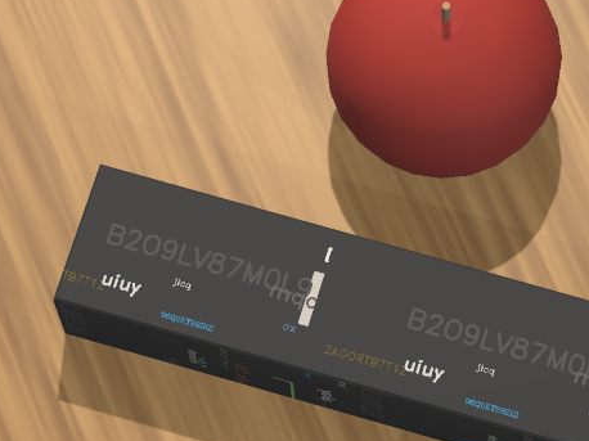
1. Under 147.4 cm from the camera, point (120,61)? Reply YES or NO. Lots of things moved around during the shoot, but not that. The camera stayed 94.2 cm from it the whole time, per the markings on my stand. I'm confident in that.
YES
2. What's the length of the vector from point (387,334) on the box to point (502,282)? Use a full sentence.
A straight line from point (387,334) on the box to point (502,282) would be 3.7 cm long.
